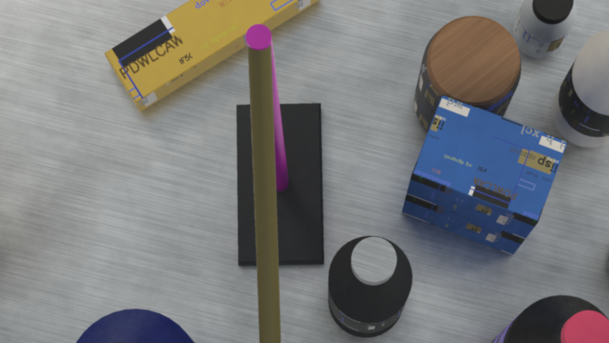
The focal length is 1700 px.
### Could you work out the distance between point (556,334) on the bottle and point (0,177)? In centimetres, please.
50.8 cm

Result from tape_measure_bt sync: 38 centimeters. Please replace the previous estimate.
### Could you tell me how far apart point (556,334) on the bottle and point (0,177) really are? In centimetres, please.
38 cm

